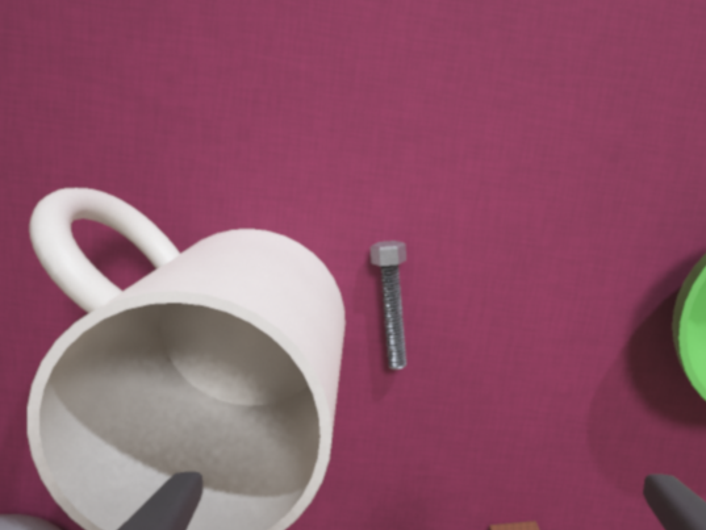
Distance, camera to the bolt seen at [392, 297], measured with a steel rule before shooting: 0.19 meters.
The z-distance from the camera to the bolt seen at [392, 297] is 0.19 meters.
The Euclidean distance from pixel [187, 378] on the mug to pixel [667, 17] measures 0.207 meters.
